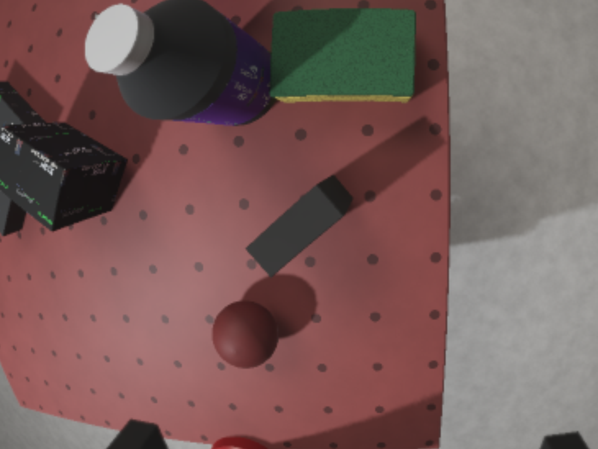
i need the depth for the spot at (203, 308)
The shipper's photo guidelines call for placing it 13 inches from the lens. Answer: 13.4 inches.
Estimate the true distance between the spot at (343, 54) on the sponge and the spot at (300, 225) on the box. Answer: 4.7 inches.
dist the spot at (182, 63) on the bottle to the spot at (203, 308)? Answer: 9.2 inches.
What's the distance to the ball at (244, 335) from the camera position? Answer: 10.9 inches.
